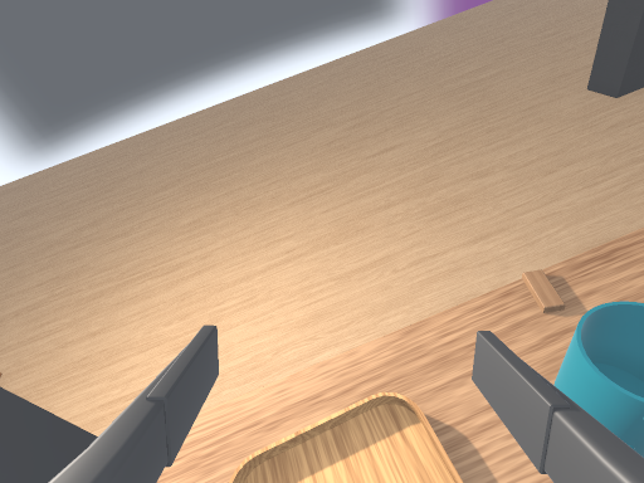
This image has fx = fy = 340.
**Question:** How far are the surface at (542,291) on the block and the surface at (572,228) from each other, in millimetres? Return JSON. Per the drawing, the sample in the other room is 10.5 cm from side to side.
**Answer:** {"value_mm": 1345}

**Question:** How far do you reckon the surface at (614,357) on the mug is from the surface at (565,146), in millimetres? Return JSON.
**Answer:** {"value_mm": 1983}

